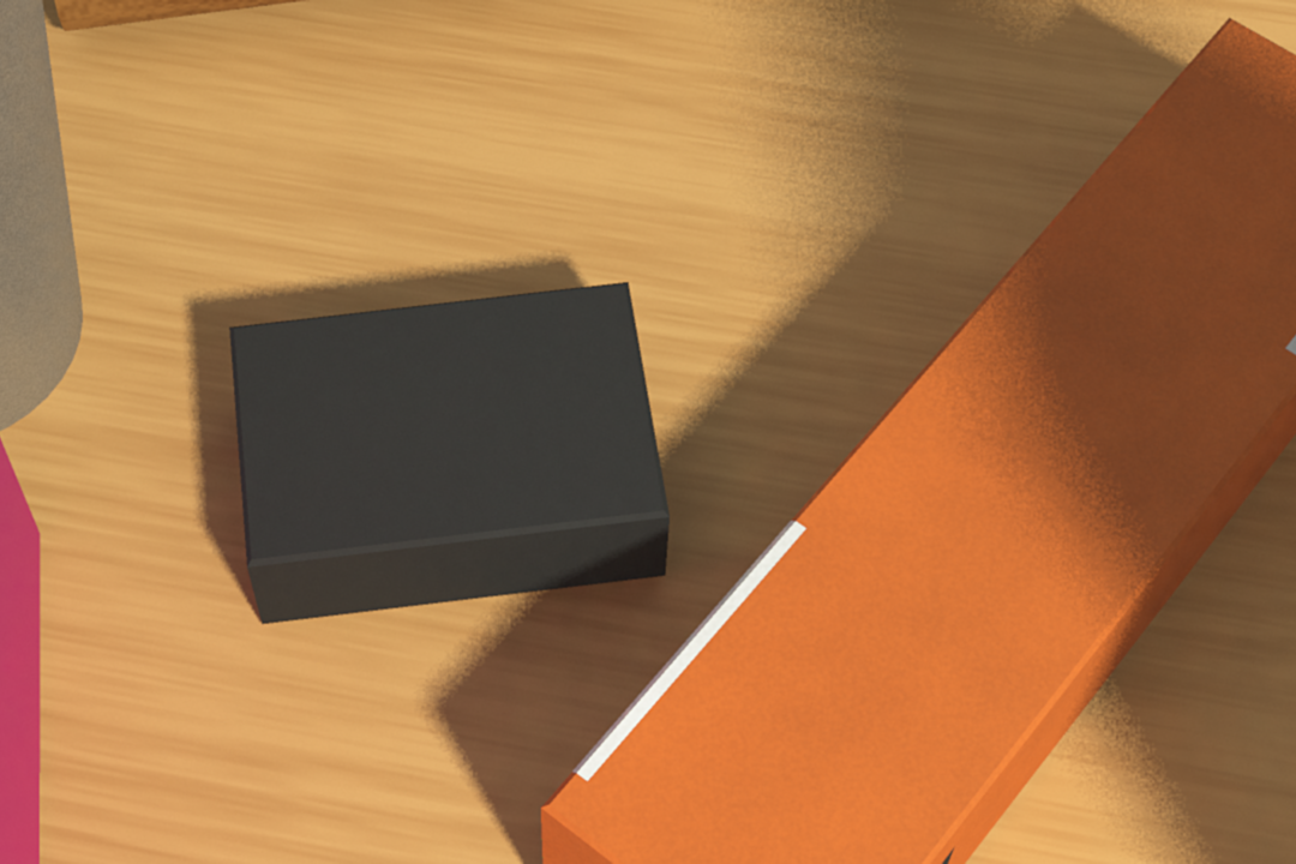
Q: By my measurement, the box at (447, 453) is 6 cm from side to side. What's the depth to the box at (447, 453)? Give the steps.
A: True size = 6.0 cm, as given
Endpoints: (240, 476), (653, 429)
Size in the image = √((653 − 240)² + (476 − 429)²) = 416 px
Focal length ≈ 2400 px
Distance from the camera = focal length × true size ÷ size in the image = 2400 × 6.0 ÷ 416 = 34.6 cm
